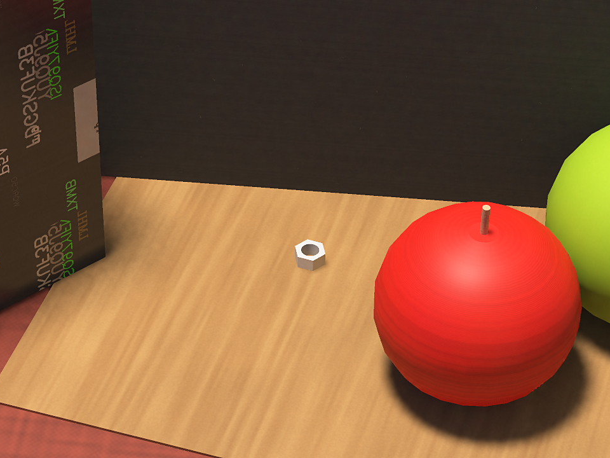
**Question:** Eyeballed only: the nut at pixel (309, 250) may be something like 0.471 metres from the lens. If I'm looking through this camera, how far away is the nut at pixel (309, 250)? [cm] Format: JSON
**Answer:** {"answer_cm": 75.6}

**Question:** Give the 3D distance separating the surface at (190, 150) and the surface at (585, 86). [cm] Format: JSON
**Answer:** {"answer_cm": 14.2}

